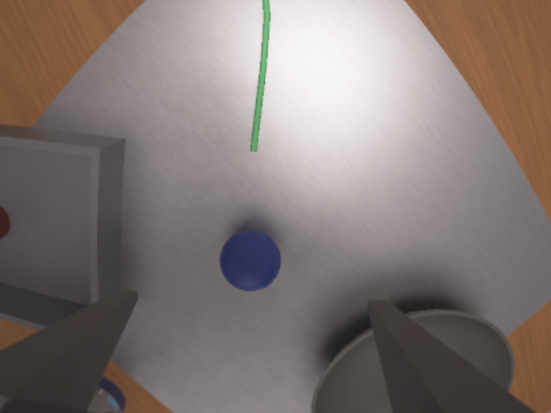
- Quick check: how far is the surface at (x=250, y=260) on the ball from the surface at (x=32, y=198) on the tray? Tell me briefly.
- ~18.7 cm
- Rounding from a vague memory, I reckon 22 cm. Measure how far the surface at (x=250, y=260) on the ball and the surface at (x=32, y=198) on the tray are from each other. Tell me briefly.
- Looks like 18.7 cm.
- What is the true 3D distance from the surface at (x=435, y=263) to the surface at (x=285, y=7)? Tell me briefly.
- Estimated: 22.1 cm.
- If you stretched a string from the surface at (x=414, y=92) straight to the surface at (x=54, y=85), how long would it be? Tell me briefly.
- roughly 26.6 cm
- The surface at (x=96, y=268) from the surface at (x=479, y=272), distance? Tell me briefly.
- Somewhere around 29.3 cm.
